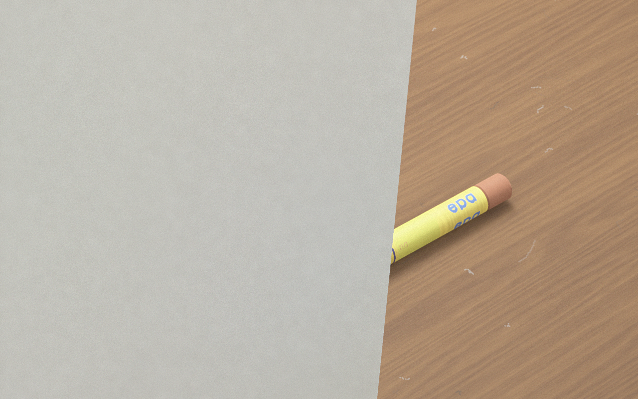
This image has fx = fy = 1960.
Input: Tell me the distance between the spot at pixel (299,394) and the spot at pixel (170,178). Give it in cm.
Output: The direct distance between the spot at pixel (299,394) and the spot at pixel (170,178) works out to 13 cm.
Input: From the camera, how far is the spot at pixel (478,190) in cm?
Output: The camera sees the spot at pixel (478,190) at a depth of 79 cm.
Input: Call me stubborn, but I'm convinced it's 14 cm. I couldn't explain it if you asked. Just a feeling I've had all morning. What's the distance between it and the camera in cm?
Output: The spot at pixel (478,190) has a depth from the camera of 79 cm.
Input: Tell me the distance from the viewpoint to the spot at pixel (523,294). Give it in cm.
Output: In camera coordinates, the spot at pixel (523,294) has a depth of 76 cm.
